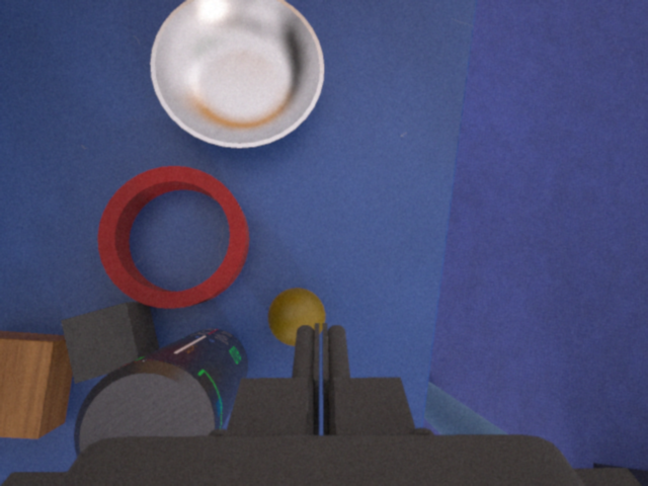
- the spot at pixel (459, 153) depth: 49.3 in.
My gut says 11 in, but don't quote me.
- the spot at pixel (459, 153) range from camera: 49.3 in.
